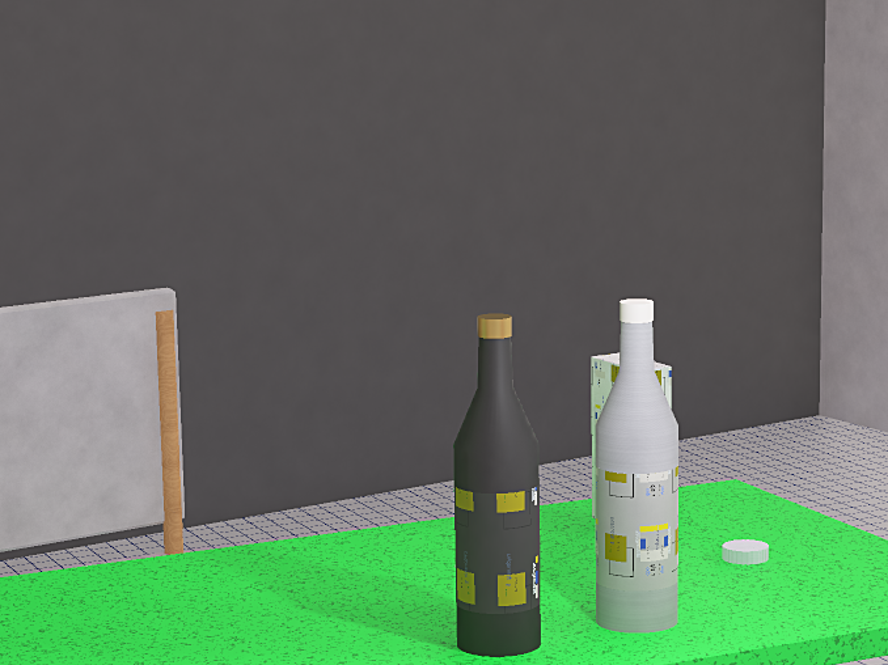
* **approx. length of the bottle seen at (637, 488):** 0.31 metres.
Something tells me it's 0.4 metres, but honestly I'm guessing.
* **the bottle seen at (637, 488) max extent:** 0.31 metres.
